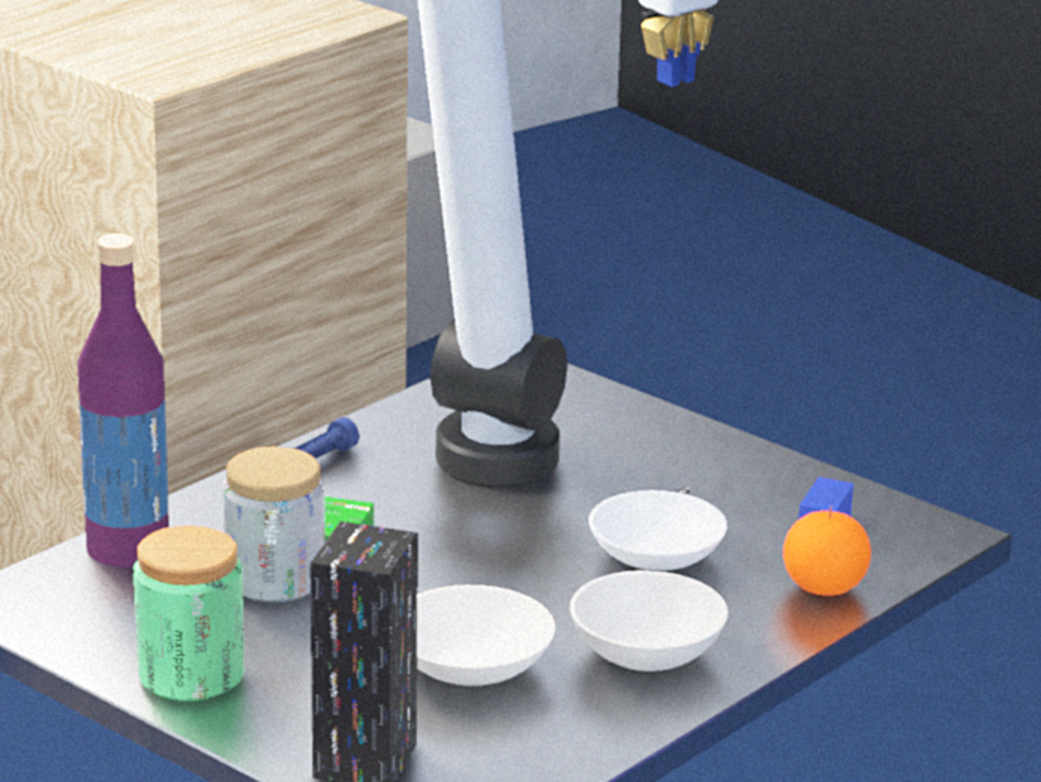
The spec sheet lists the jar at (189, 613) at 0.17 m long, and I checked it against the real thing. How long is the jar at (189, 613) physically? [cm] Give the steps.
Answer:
True span ≈ 17.0 cm (from the question)
No estimate is needed, so the answer is 17.0 cm.
